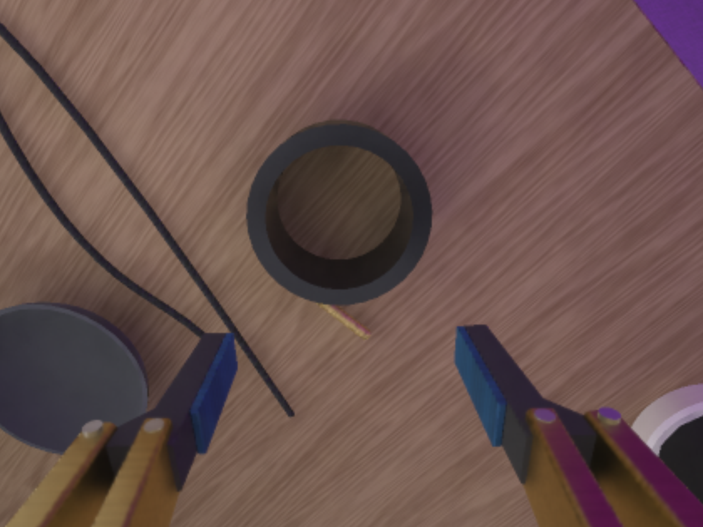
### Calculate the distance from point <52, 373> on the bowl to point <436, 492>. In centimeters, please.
30.8

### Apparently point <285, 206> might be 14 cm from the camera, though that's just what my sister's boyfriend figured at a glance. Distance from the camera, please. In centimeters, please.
27.2

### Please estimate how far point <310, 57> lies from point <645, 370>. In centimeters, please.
30.9

